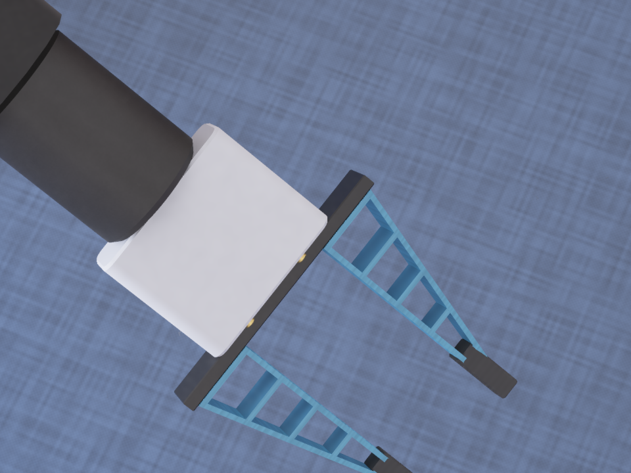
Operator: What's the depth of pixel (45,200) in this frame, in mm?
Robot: It's roughly 1261 mm from the lens.
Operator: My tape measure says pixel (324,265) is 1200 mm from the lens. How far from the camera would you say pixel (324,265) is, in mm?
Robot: 1200 mm, as you mentioned.
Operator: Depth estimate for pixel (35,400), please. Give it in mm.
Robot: The depth is 1164 mm.
